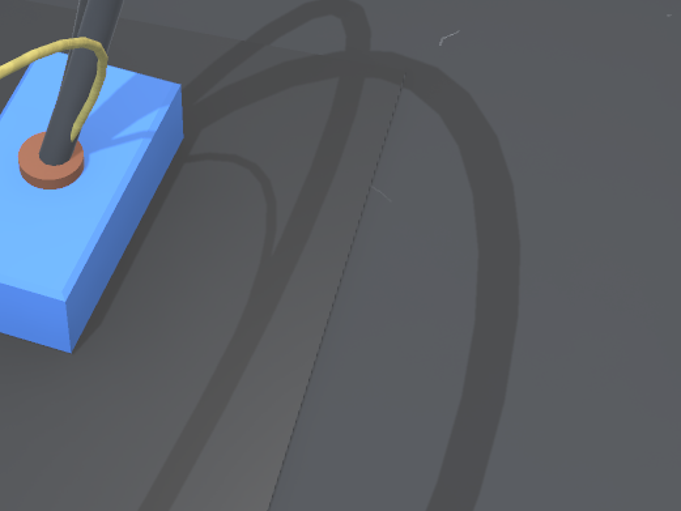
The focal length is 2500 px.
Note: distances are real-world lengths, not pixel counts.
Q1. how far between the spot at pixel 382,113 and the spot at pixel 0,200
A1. around 150 mm

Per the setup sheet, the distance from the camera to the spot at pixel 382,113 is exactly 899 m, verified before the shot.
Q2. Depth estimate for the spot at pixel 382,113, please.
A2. Roughly 899 mm. The 899 m figure must have the wrong number or unit.

